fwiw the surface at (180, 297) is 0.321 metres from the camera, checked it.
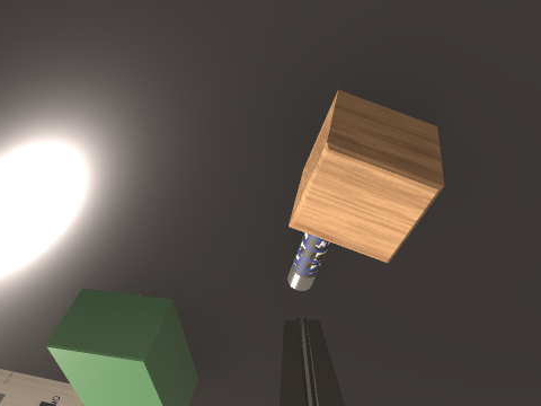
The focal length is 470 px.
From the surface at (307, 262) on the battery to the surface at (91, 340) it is 0.153 metres.
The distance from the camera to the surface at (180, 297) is 0.321 metres.
